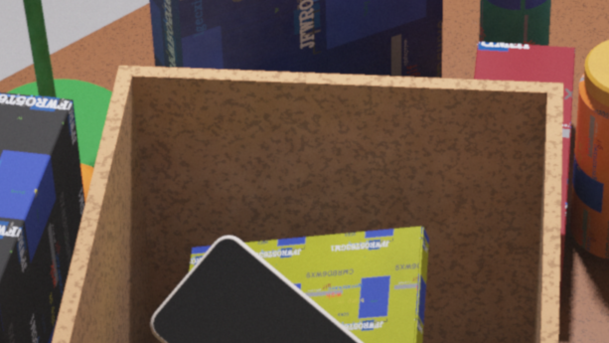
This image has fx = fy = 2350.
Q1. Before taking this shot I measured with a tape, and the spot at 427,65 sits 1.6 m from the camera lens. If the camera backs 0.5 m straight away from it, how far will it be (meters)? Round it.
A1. 2.1

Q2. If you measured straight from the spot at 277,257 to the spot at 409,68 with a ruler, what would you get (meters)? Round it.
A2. 0.3

